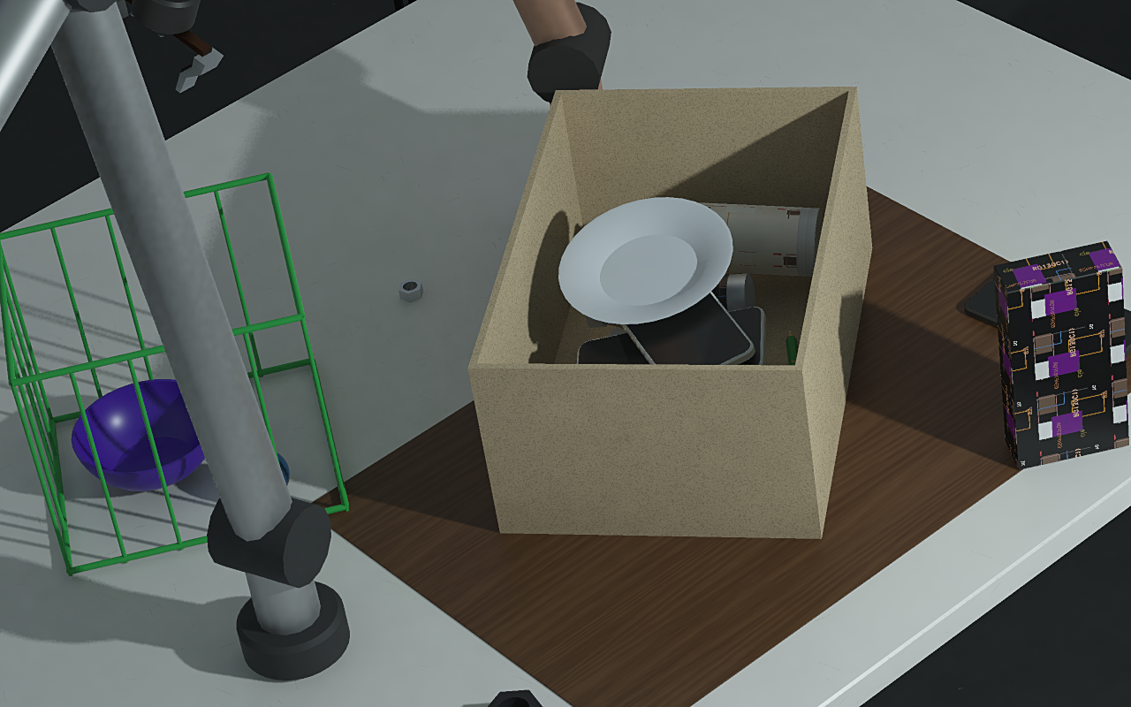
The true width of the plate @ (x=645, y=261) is 14 centimetres.
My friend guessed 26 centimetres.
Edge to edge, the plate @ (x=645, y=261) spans 14 centimetres.
